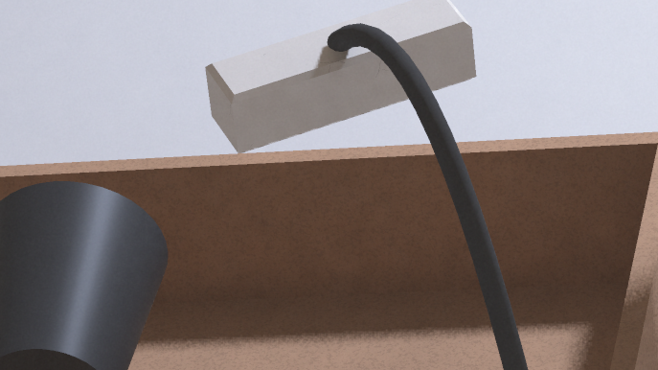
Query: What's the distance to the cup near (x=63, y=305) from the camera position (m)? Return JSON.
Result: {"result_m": 2.06}
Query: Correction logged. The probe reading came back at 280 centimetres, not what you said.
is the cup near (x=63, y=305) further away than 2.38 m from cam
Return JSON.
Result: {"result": true}
